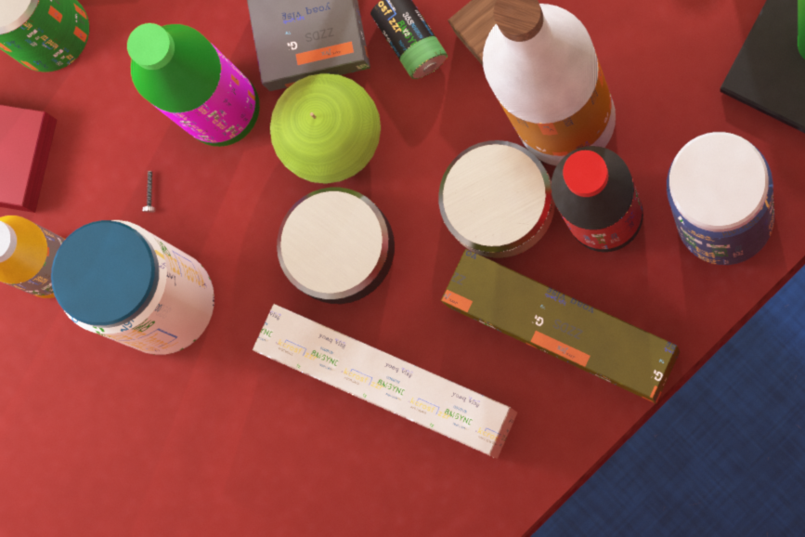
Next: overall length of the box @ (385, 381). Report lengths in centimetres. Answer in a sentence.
It measures roughly 20 centimeters.

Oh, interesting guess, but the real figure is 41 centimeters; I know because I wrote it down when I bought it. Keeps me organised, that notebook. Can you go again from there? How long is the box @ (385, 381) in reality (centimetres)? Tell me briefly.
41 centimeters end to end.

